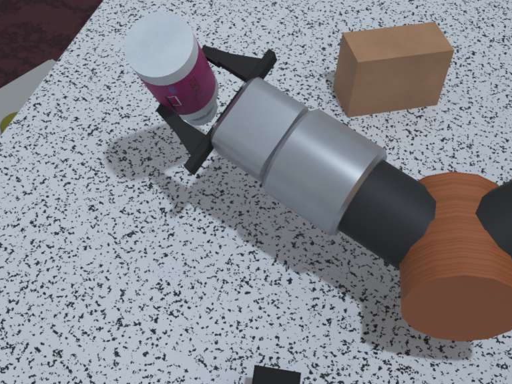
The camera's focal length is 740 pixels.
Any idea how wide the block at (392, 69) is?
4 in
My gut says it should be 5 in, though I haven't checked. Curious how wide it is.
4 in
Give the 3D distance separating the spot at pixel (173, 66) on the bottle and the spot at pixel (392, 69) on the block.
9 in
